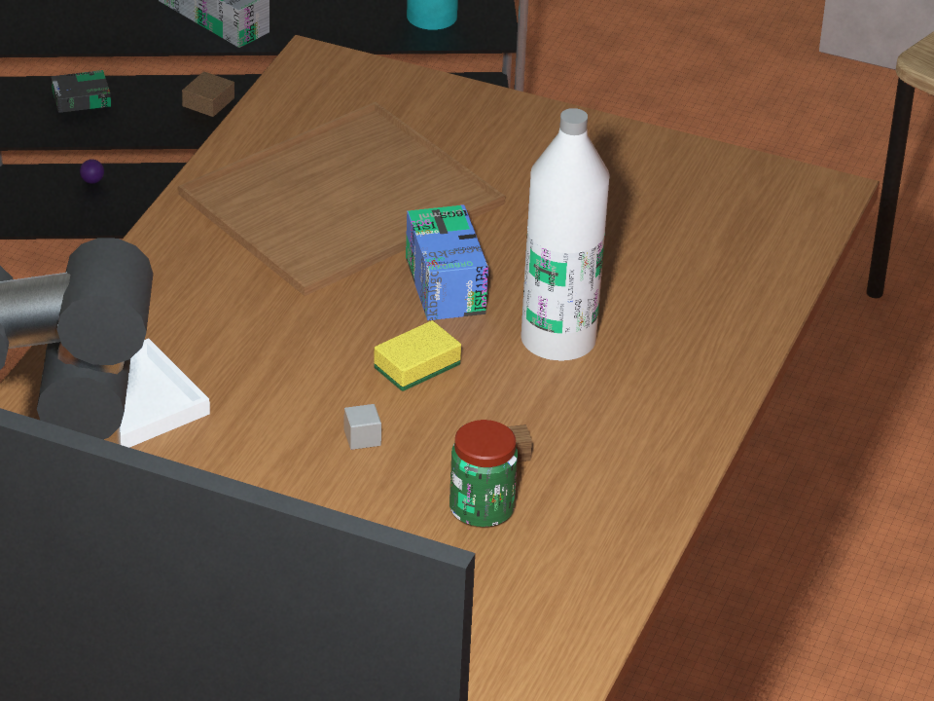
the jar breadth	0.2 feet.
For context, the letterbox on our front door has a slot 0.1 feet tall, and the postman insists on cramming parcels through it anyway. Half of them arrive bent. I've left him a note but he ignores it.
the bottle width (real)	0.3 feet.
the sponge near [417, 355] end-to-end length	0.3 feet.
